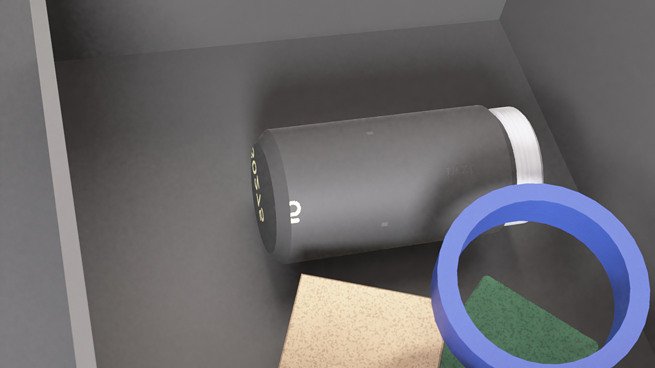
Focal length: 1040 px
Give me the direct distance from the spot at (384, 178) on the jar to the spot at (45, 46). About 18.5 cm.
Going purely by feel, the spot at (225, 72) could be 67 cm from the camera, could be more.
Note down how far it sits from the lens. About 62.6 cm.
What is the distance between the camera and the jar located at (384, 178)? About 51.4 cm.
